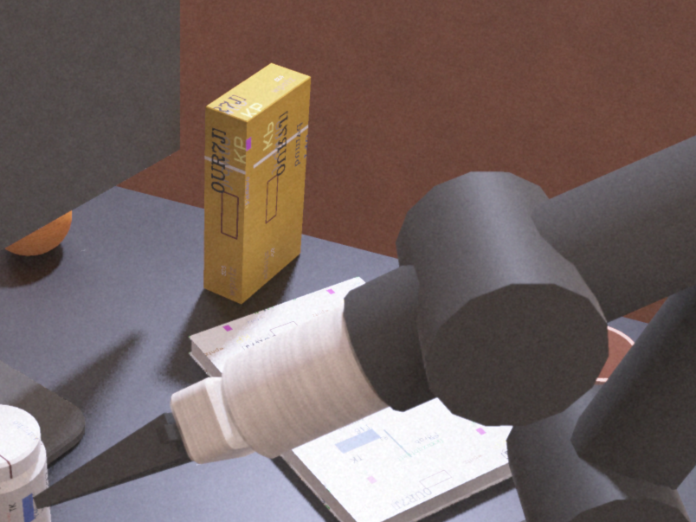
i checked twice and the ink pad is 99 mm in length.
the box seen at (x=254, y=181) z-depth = 1088 mm
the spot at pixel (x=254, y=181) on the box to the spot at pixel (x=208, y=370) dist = 151 mm
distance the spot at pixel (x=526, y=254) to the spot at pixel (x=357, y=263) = 548 mm
